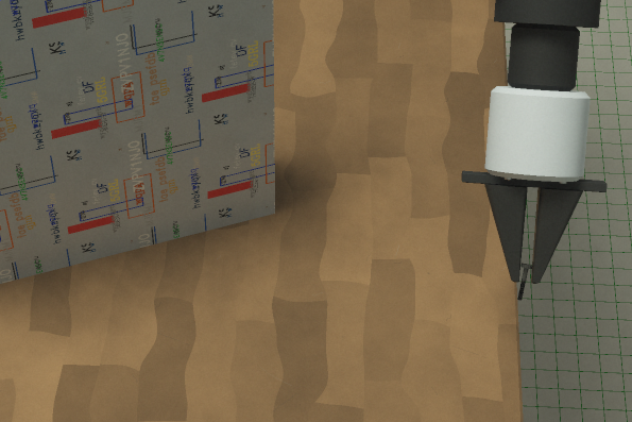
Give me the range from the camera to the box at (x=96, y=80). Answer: Approximately 103.3 centimetres.
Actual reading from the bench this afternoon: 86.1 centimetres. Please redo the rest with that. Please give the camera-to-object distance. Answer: The answer is 86.1 centimetres.
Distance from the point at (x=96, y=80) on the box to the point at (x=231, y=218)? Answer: 16.2 centimetres
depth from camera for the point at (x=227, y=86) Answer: 89.9 centimetres from the camera.
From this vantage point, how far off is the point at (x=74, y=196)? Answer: Depth: 92.7 centimetres.
